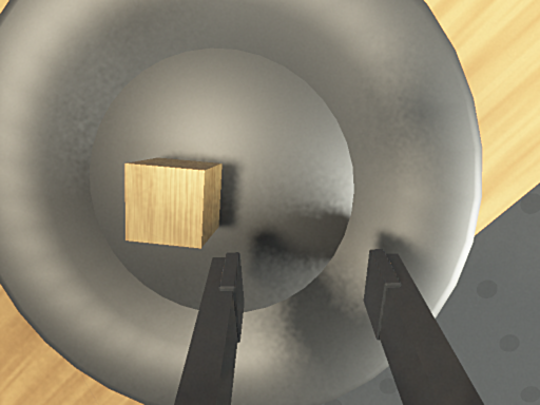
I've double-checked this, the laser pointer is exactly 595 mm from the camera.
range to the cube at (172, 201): 126 mm
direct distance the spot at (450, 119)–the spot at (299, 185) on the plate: 64 mm
